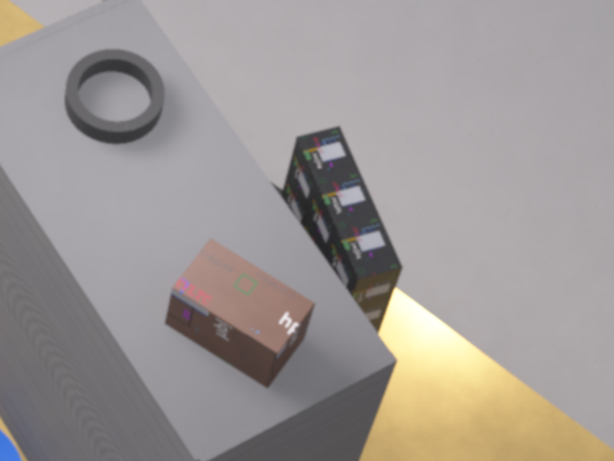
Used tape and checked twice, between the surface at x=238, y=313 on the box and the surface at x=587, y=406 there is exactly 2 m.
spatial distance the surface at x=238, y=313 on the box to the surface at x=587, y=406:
2 m
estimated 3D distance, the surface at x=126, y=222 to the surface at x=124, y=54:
0.23 m
